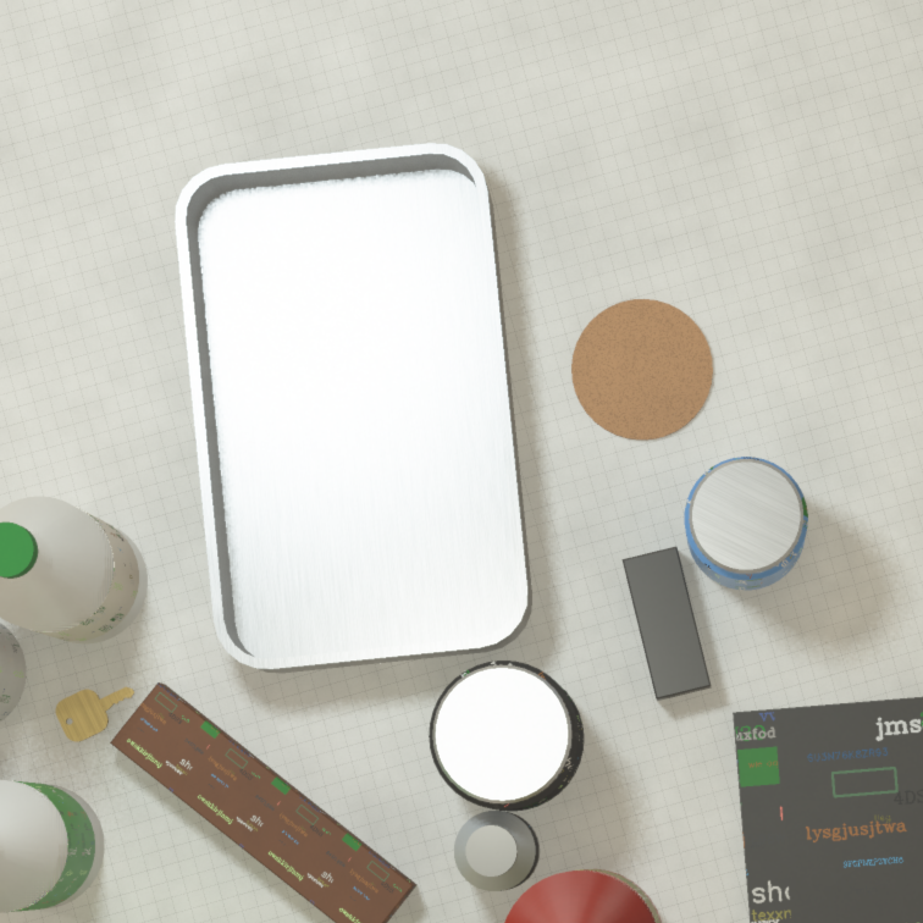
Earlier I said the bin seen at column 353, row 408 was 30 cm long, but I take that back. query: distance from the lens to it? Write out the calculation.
Actual size ≈ 30.7 cm
Edge pixels: (327, 154), (378, 662)
Size in pixels = √((378 − 327)² + (662 − 154)²) = 511 px
Focal length ≈ 4520 px
Distance = focal length × actual size ÷ size in pixels = 4520 × 30.7 ÷ 511 = 271.6 cm
